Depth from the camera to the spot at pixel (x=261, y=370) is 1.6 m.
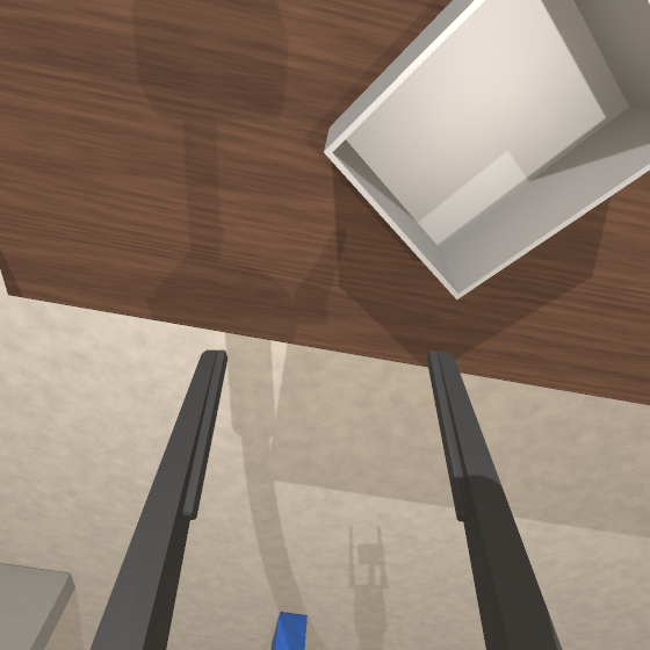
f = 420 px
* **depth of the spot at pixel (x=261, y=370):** 1.6 m.
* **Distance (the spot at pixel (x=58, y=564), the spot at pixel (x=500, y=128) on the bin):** 3.315 m.
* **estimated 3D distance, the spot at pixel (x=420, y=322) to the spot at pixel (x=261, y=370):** 1.317 m.
